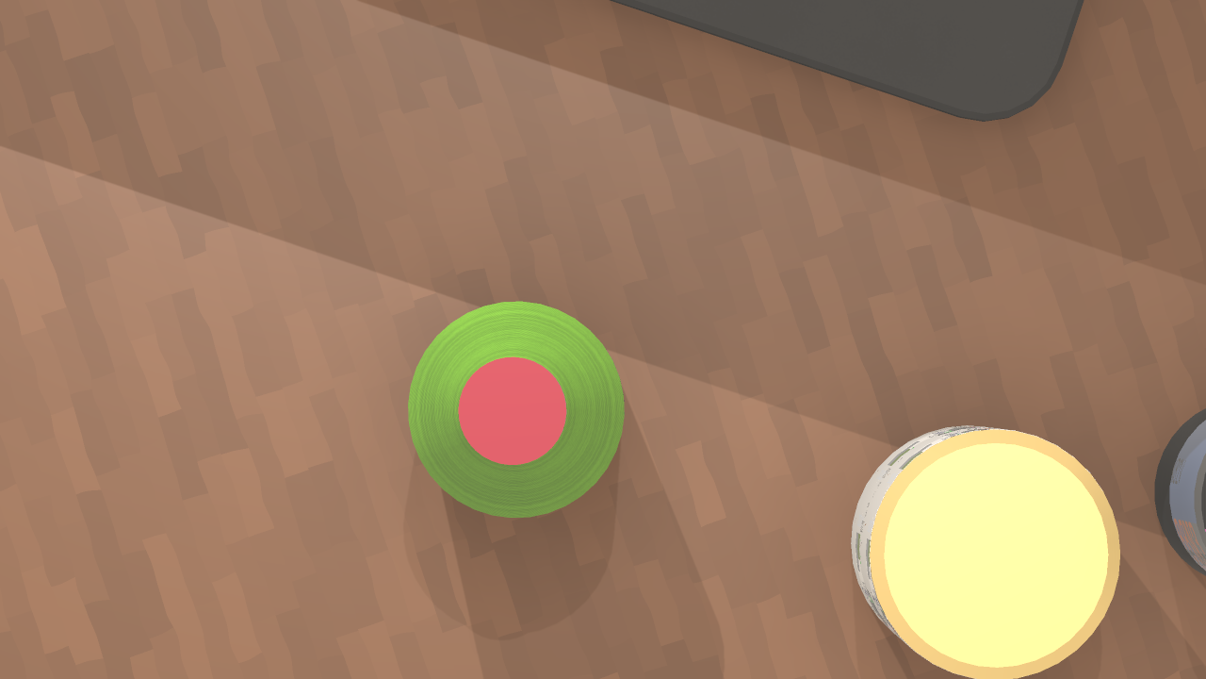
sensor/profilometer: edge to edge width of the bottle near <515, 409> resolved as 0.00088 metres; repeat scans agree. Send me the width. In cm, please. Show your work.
0.00088 metres can't be right, so I'll go by the picture.
Distance ≈ 132.2 cm
Opposite edges: (408, 409), (624, 409)
Span in pixels = 624 - 408 = 216 px
Focal length ≈ 4570 px
Physical span = distance × span in pixels / focal length = 132.2 × 216 / 4570 = 6.2 cm
